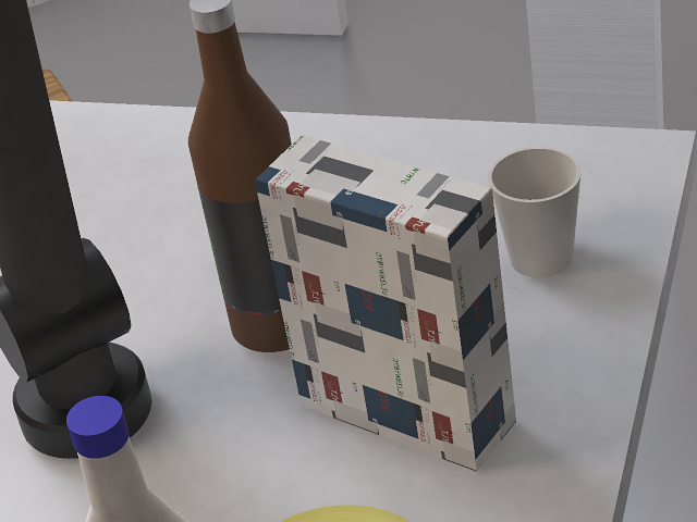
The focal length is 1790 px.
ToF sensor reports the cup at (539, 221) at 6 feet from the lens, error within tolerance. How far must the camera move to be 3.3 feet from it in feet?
Going by the figure you gave, it's 2.7 feet.

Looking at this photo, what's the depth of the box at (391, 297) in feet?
The camera is separated from the box at (391, 297) by 5.2 feet.

